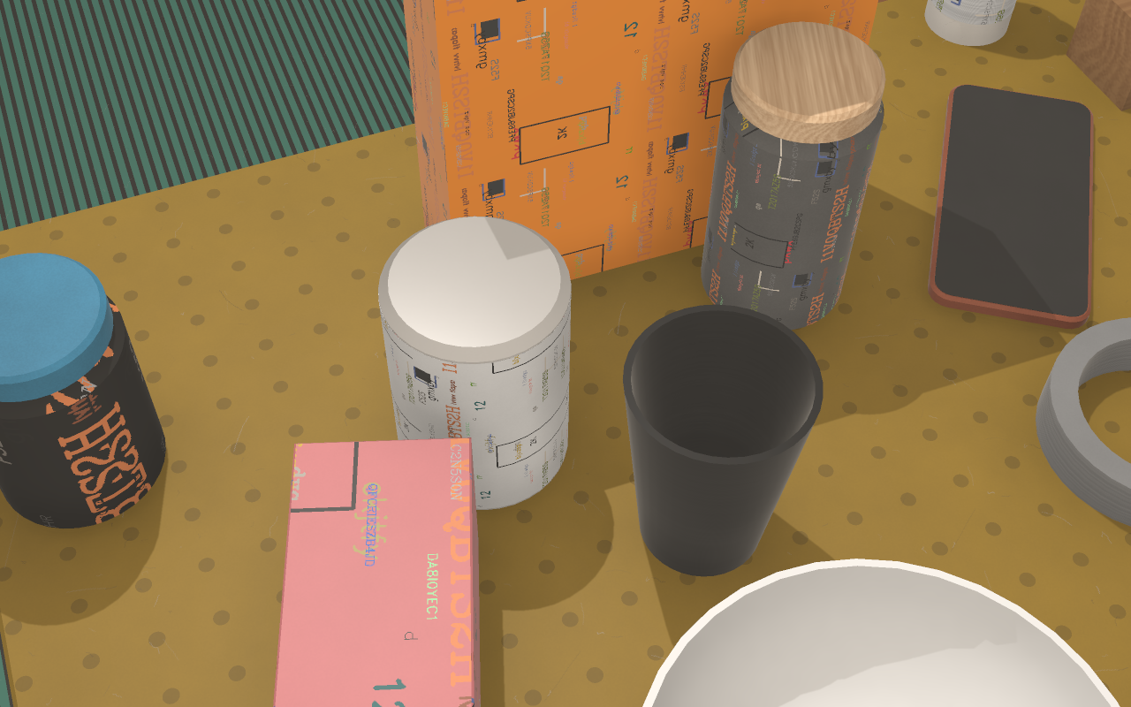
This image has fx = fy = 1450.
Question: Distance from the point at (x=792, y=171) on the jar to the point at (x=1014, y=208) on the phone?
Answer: 7.2 inches

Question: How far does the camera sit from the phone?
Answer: 28.4 inches

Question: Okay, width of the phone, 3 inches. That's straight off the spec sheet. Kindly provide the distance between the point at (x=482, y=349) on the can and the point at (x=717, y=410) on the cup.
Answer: 4.6 inches

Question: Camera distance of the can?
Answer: 21 inches

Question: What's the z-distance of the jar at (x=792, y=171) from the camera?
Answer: 23.4 inches

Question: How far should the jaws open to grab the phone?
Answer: 3 inches

